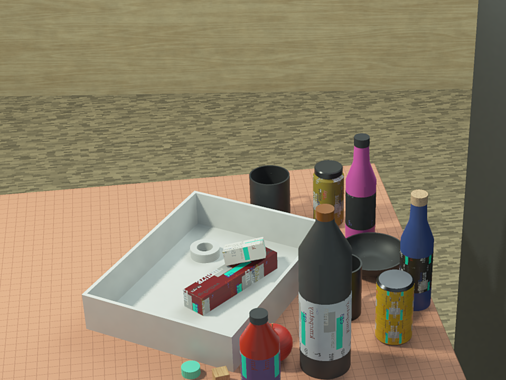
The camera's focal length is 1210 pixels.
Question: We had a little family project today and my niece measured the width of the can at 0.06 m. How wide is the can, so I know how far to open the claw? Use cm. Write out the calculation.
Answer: True size ≈ 6.0 cm (your figure)
No estimate is needed, so the answer is 6.0 cm.
